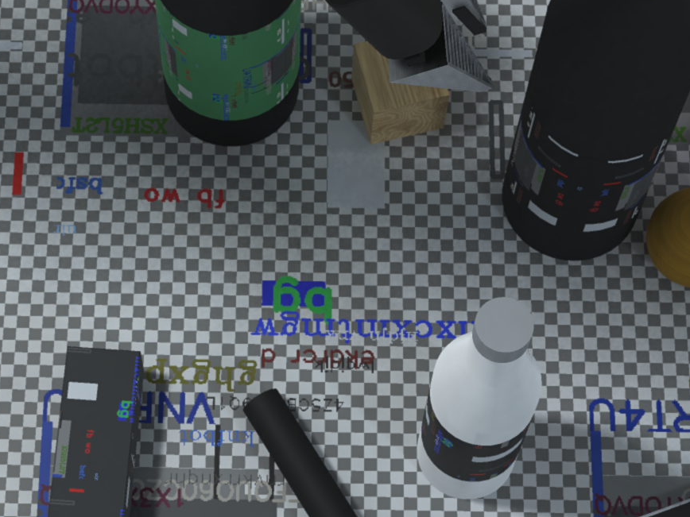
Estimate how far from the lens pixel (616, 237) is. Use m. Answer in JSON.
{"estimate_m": 1.333}

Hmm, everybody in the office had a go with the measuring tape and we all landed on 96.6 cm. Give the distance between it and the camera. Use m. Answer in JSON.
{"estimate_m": 0.966}

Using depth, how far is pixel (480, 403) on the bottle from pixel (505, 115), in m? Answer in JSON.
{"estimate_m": 0.216}

